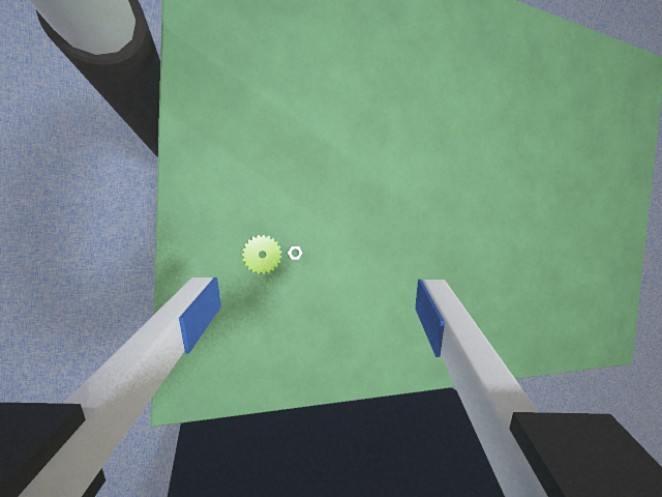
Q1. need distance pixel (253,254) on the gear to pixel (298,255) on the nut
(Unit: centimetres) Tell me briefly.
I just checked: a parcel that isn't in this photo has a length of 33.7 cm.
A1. Straight line: 5.5 centimeters.

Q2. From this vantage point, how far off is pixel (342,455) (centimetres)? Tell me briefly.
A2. Close to 78.5 centimeters.

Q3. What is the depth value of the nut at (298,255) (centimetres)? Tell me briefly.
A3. 40.6 centimeters.

